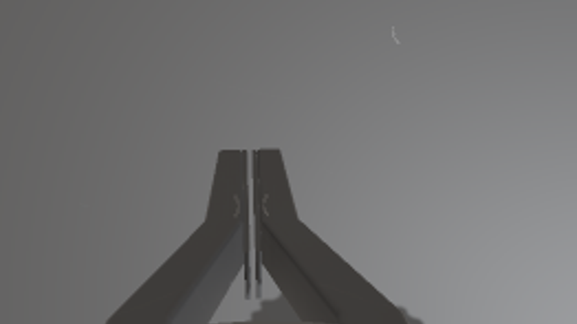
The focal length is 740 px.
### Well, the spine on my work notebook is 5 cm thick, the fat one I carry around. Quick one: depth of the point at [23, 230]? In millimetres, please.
209 mm

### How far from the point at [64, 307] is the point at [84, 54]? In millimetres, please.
76 mm

